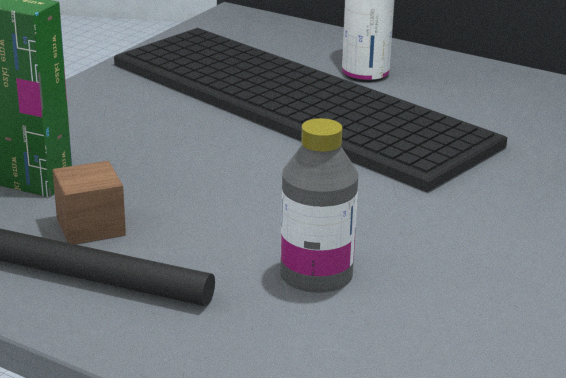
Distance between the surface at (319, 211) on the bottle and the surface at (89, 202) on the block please 199 millimetres
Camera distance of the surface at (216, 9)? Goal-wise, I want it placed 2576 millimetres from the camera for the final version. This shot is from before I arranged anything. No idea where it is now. 1449 millimetres
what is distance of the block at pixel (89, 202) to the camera 915 millimetres
